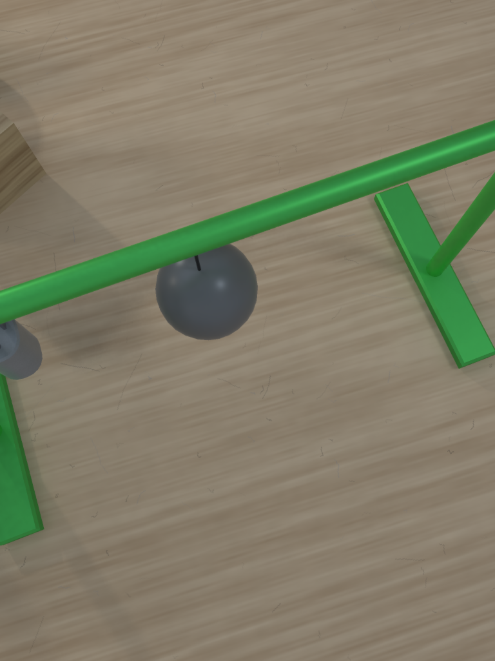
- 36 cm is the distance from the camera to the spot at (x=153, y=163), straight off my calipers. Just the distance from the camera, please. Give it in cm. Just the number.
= 36
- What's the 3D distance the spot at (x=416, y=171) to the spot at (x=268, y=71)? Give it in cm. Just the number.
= 23.3
